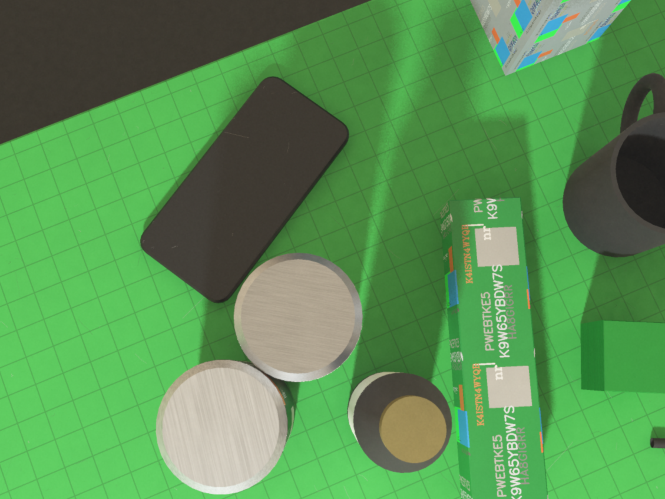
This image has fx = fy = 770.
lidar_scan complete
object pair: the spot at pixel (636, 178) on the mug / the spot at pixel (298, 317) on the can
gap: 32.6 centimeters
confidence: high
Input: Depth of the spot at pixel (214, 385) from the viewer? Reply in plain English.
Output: Measured from the camera, the spot at pixel (214, 385) is 45.9 centimeters away.
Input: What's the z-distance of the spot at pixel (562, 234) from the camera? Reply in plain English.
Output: Relative to the camera, the spot at pixel (562, 234) sits at a depth of 62.4 centimeters.
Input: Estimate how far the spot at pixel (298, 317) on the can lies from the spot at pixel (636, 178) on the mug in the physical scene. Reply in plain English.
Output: The spot at pixel (636, 178) on the mug and the spot at pixel (298, 317) on the can are 32.6 centimeters apart.
